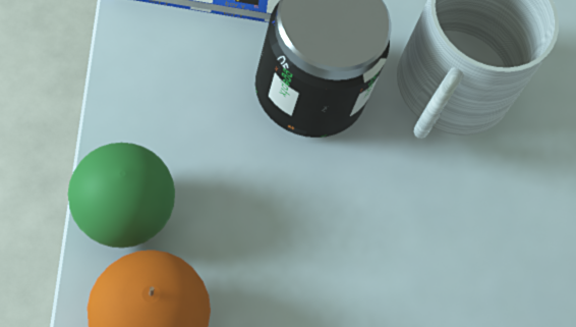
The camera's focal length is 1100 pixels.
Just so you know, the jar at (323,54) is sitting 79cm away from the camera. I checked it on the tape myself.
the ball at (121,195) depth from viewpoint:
76.4cm
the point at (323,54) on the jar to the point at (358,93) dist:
5.2cm
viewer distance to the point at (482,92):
83.9cm
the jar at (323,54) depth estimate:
79cm
